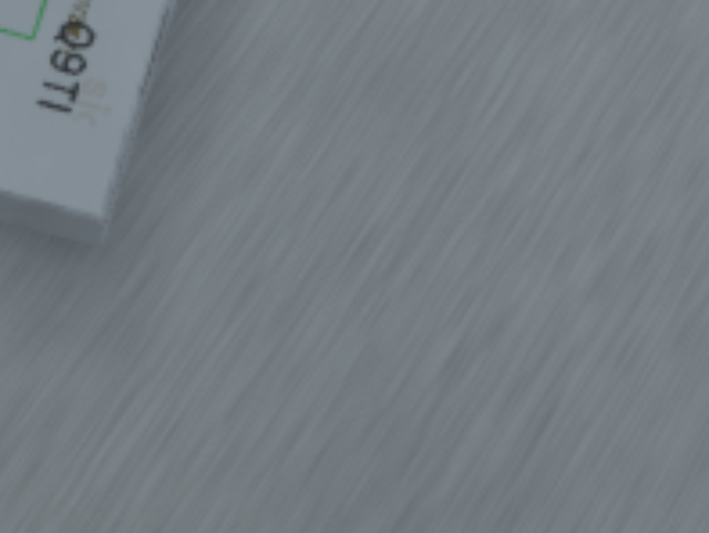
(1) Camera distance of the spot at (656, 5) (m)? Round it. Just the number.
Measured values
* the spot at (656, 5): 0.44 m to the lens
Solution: 0.44
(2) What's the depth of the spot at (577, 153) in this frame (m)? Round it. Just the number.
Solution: 0.43
